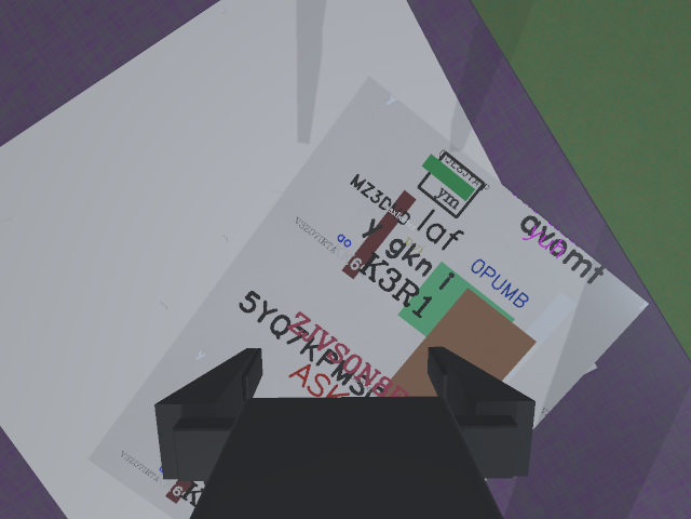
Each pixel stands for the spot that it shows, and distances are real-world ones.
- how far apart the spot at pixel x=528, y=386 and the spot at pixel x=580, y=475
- approx. 2.7 inches
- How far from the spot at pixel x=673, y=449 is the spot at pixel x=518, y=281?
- approx. 5.8 inches
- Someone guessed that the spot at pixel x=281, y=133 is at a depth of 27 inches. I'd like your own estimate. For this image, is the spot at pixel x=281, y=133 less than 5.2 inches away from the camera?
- no
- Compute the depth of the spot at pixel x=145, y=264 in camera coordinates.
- approx. 8.7 inches
